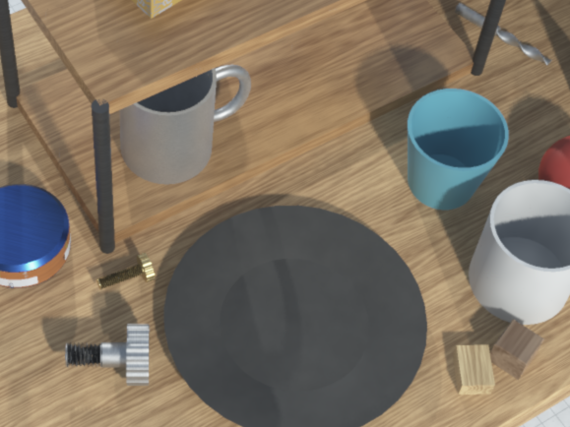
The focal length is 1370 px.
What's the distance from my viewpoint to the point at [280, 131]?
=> The distance from the camera to the point at [280, 131] is 1.208 metres.
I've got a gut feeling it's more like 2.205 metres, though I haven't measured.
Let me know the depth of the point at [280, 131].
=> The point at [280, 131] is at a depth of 1.208 metres.
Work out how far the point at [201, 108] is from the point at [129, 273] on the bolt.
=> Taking depth into account, the point at [129, 273] on the bolt and the point at [201, 108] are 0.147 metres apart.
